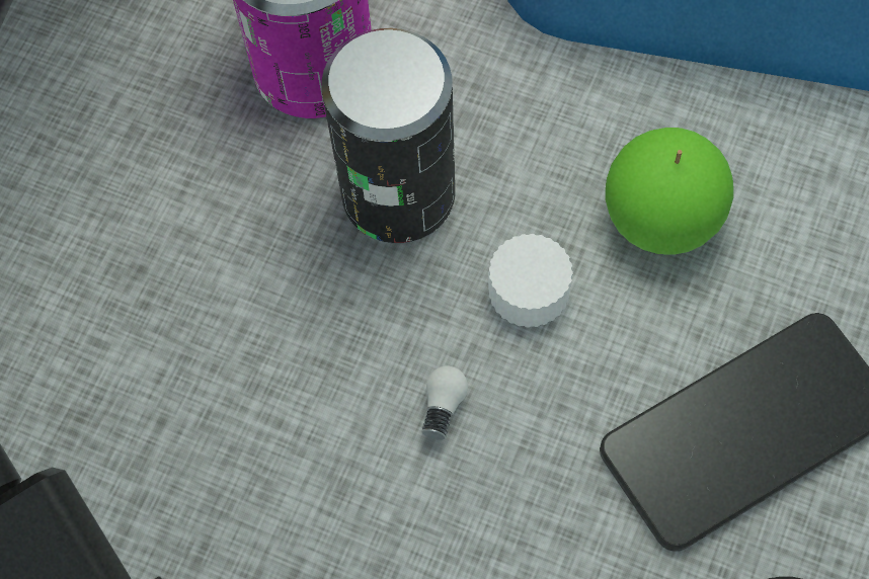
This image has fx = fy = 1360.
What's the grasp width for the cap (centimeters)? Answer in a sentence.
The cap measures 4.4 centimeters across.

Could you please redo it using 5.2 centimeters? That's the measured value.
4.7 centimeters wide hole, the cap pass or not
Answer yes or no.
no

